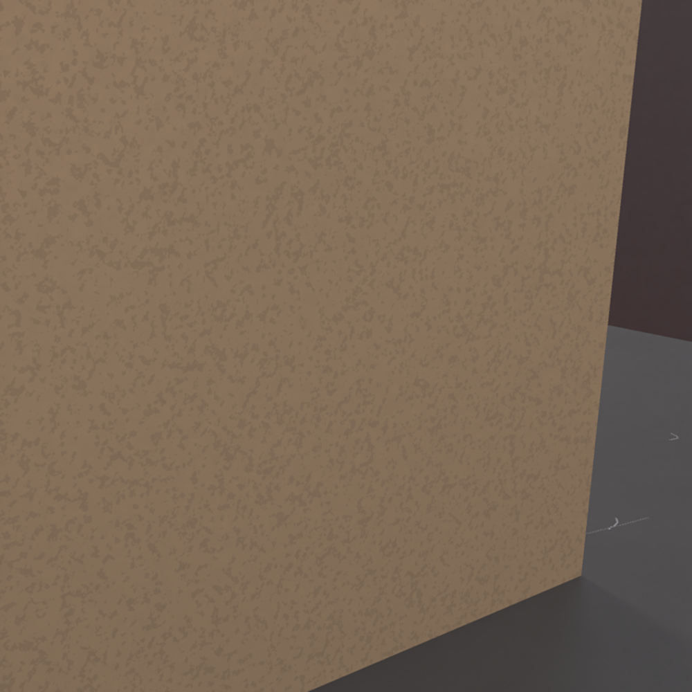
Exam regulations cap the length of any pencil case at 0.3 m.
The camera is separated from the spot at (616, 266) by 2.591 m.
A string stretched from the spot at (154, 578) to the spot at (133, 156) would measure 0.079 m.
